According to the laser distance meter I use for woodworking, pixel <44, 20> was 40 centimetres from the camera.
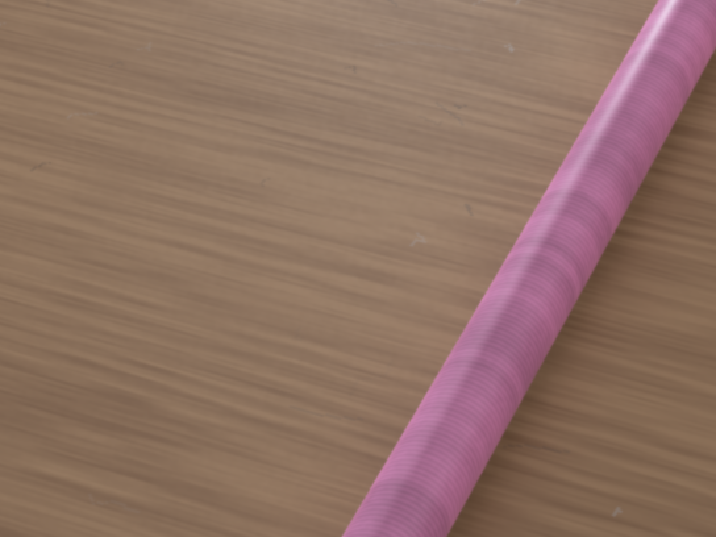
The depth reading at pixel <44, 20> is 40 centimetres.
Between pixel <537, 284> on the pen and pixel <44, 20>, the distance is 9.6 centimetres.
